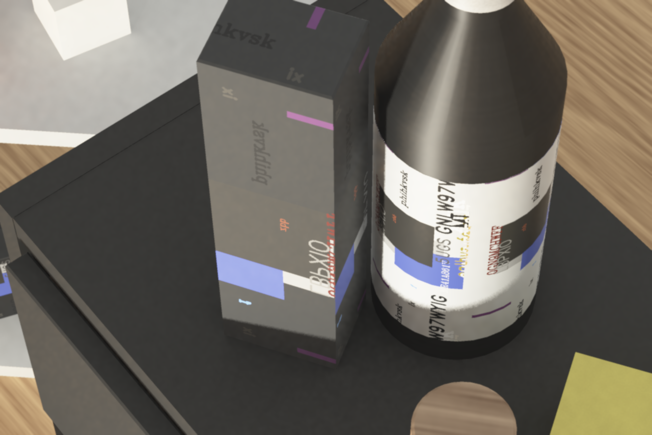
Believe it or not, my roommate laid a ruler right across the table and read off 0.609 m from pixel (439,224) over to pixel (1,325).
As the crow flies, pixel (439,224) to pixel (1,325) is 0.609 m.
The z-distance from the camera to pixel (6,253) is 1.047 m.
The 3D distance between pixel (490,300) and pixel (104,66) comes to 0.399 m.
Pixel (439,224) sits 0.52 m from the camera.
